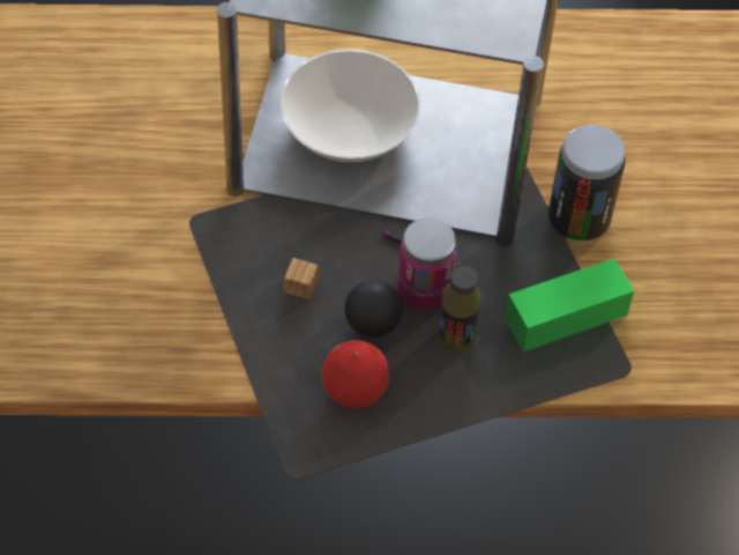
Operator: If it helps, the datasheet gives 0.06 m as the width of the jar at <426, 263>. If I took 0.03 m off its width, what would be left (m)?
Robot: 0.03
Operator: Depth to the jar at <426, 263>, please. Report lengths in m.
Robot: 1.97
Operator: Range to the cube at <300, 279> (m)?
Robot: 2.04
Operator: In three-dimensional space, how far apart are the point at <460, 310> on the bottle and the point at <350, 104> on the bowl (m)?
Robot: 0.38
